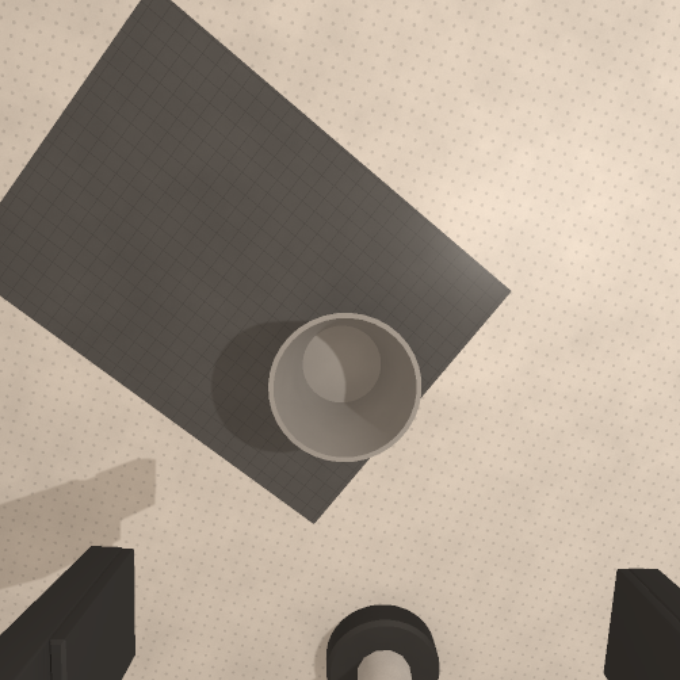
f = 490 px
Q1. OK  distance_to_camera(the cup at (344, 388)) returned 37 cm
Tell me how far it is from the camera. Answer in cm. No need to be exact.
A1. 37 cm

